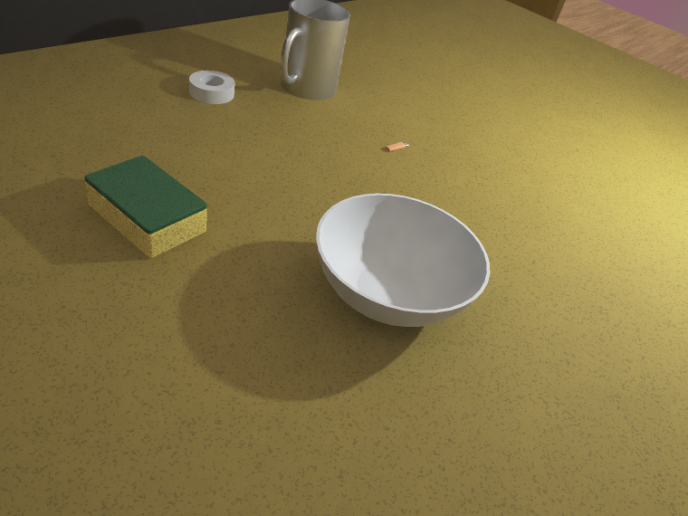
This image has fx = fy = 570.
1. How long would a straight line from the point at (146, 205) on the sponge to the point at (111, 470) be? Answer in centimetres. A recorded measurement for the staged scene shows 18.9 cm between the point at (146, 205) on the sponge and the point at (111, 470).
18.9 cm
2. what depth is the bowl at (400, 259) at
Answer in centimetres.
~44.9 cm
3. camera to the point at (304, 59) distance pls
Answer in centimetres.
~60.4 cm
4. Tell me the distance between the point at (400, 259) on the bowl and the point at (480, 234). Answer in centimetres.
~9.5 cm
